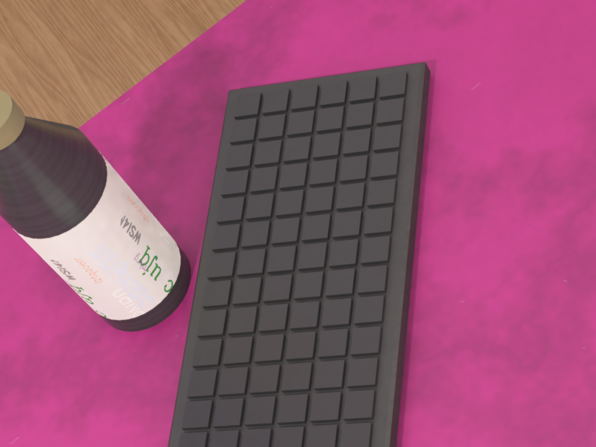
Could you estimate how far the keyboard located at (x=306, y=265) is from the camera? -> It's about 89.6 cm away.
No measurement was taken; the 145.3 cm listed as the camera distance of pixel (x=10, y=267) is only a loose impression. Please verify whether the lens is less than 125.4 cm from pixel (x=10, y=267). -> yes
